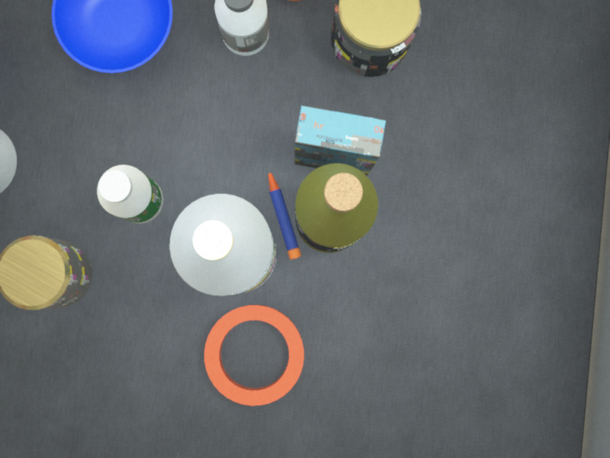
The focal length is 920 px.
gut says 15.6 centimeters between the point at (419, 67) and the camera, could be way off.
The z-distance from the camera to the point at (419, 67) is 103.9 centimeters.
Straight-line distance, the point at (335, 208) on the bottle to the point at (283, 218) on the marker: 29.1 centimeters.
